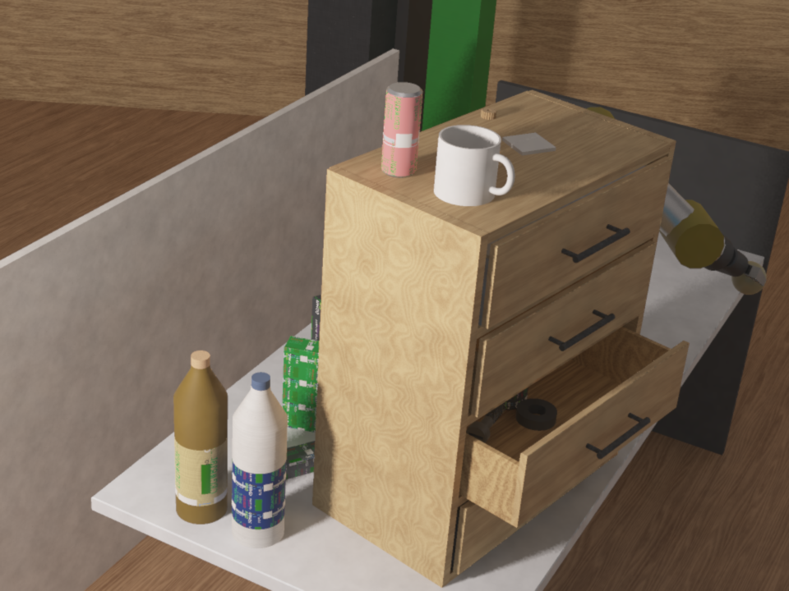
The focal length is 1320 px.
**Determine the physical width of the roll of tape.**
roughly 0.07 meters

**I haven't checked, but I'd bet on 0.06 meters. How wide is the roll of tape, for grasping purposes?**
roughly 0.07 meters

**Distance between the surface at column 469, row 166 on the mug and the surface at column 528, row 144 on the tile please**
roughly 0.26 meters

